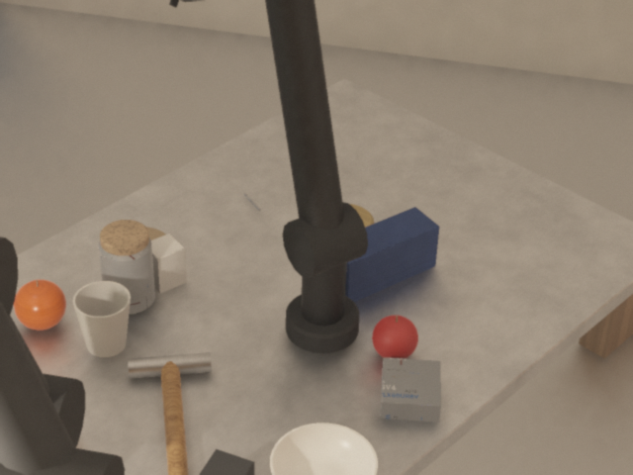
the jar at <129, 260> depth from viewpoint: 1.81 m
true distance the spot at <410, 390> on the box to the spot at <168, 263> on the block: 0.41 m
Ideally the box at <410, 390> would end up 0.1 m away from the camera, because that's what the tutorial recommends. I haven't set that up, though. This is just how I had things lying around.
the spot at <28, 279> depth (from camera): 1.93 m
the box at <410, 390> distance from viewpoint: 1.72 m
